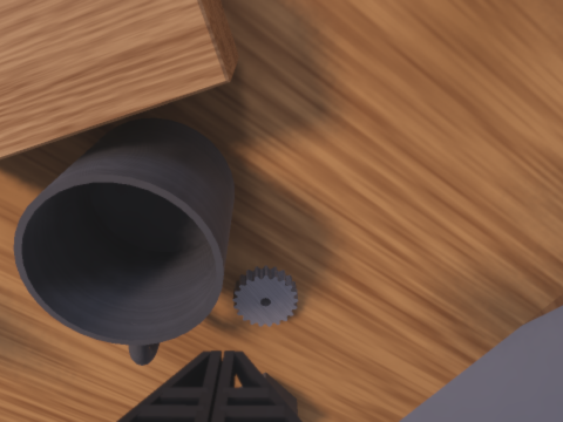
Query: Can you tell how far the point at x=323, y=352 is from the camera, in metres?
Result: 0.295m
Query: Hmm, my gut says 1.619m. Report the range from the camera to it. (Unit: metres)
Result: 0.295m
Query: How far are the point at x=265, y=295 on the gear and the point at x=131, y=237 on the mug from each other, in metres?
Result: 0.087m
